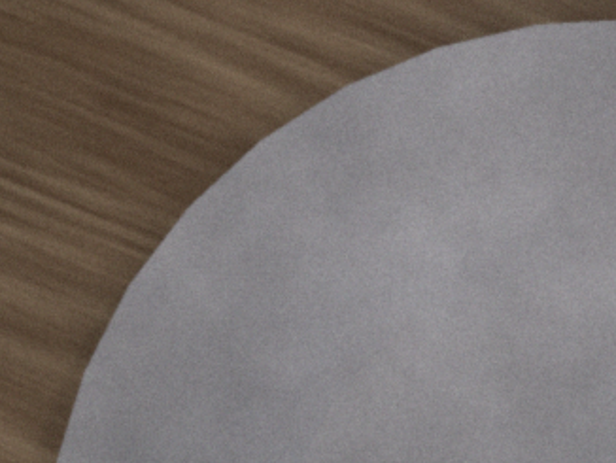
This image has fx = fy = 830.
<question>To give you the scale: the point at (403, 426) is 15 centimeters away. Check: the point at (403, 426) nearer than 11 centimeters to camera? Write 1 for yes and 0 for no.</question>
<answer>0</answer>
